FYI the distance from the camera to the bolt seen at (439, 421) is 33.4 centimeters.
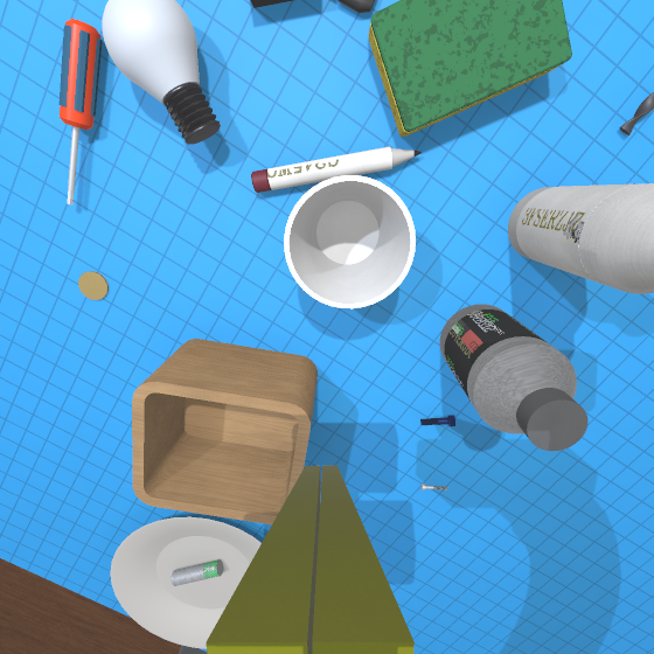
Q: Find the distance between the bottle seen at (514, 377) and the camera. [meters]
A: 0.218 m
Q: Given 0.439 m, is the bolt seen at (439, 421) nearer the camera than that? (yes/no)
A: yes
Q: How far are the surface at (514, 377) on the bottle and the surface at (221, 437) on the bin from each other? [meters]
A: 0.249 m
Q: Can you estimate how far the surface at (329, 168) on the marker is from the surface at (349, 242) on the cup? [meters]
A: 0.053 m
